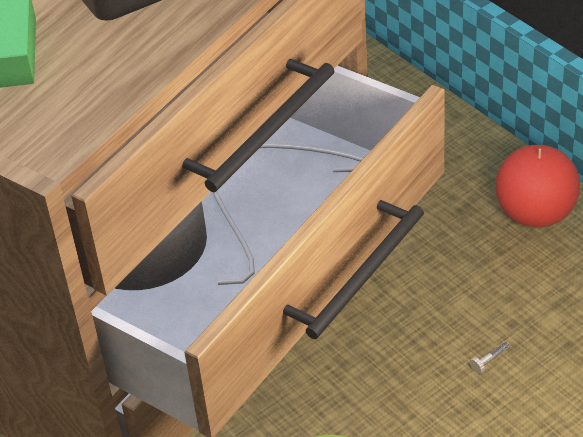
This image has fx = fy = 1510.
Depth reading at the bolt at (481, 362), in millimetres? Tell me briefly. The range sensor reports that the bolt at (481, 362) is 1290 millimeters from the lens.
The depth of the bolt at (481, 362) is 1290 millimeters.
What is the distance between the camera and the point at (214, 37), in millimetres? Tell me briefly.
The depth of the point at (214, 37) is 1084 millimeters.
